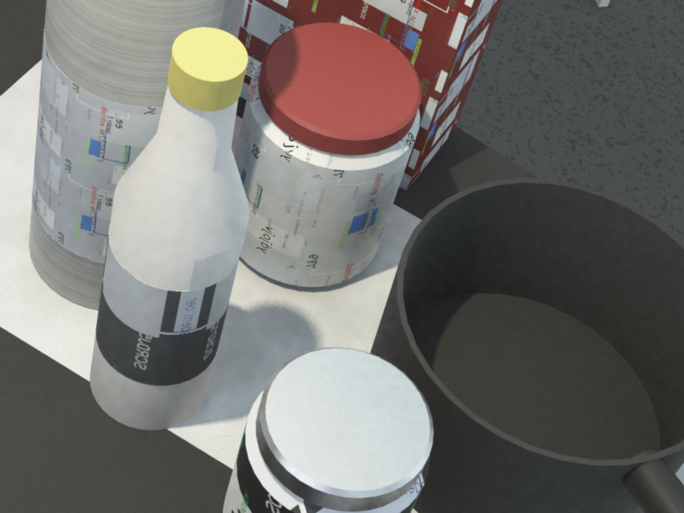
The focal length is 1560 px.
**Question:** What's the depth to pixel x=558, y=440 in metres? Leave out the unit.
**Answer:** 0.815

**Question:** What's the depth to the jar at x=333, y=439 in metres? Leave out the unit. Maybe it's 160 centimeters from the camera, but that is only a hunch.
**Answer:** 0.62

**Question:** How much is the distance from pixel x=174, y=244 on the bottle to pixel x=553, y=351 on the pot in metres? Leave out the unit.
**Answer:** 0.27

